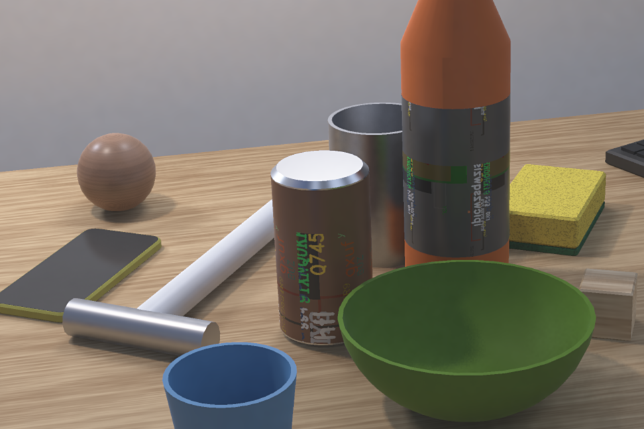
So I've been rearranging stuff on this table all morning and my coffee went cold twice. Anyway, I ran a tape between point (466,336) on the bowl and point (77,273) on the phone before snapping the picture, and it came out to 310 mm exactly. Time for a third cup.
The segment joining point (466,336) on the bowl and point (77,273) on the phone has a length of 310 mm.
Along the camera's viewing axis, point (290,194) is 903 mm out.
